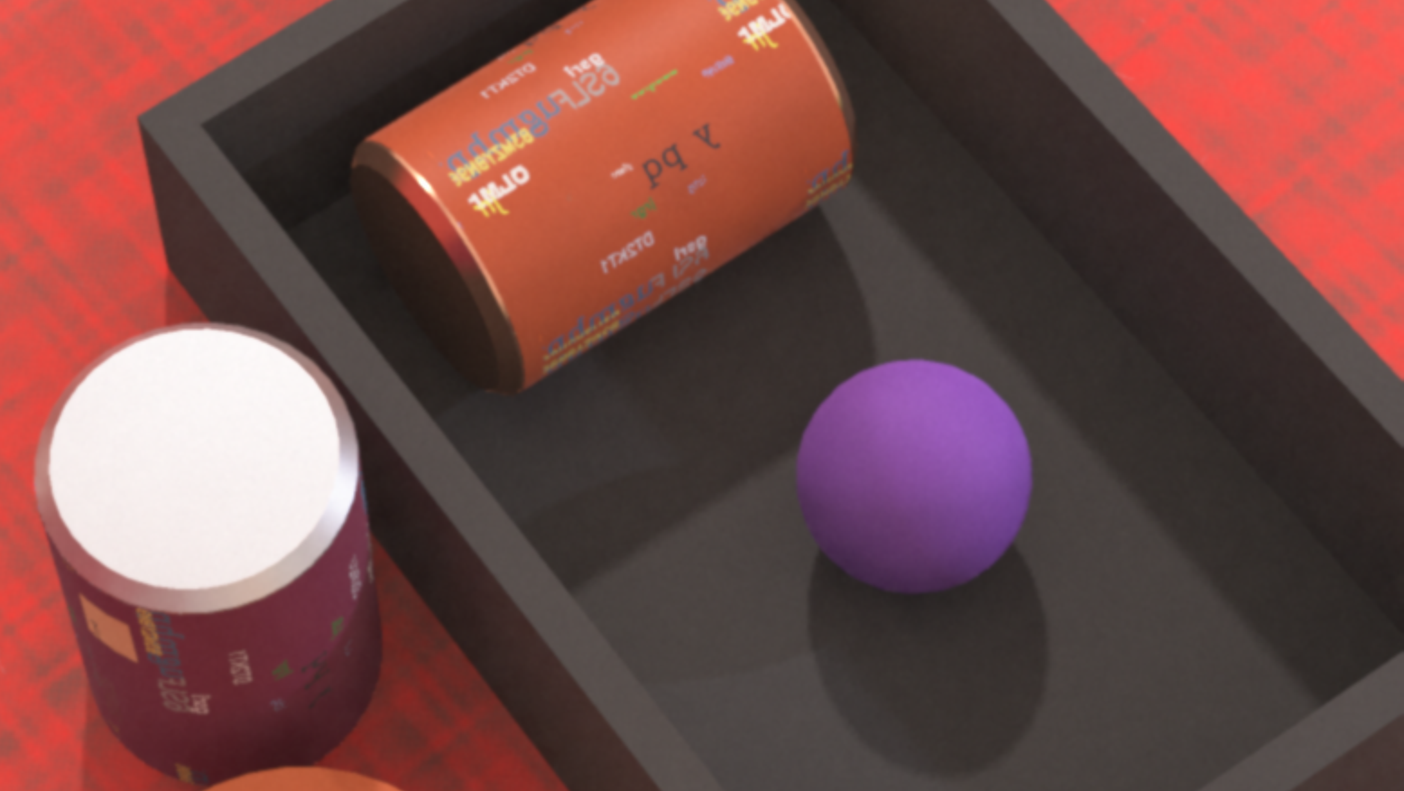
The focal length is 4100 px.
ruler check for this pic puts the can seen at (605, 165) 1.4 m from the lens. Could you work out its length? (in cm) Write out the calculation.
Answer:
Depth ≈ 140.0 cm, as given
Edge pixels: (397, 294), (815, 30)
Size in pixels = sqrt((815 - 397)^2 + (294 - 30)^2) = 494 px
True size = depth * size in pixels / focal length = 140.0 * 494 / 4100 = 16.9 cm
